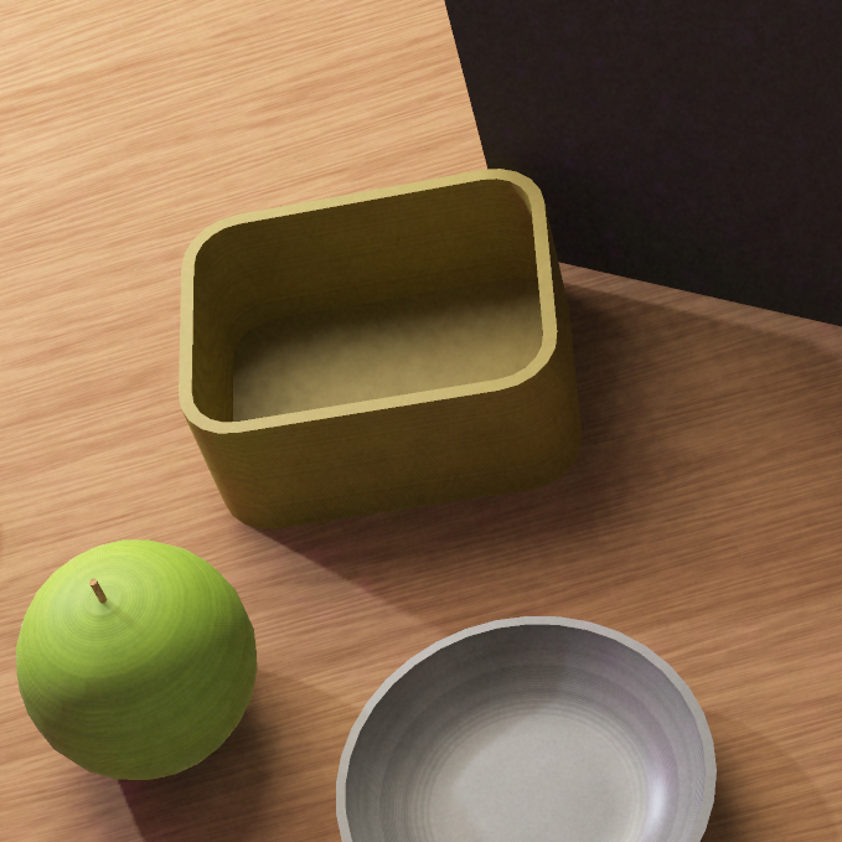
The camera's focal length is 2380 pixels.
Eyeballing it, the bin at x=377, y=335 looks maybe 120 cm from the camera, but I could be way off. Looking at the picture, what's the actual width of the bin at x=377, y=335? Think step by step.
Depth ≈ 78.6 cm
Opposite edges: (179, 380), (570, 320)
Span in pixels = sqrt((570 - 179)^2 + (380 - 320)^2) = 396 px
True span = depth * span in pixels / focal length = 78.6 * 396 / 2380 = 13.1 cm
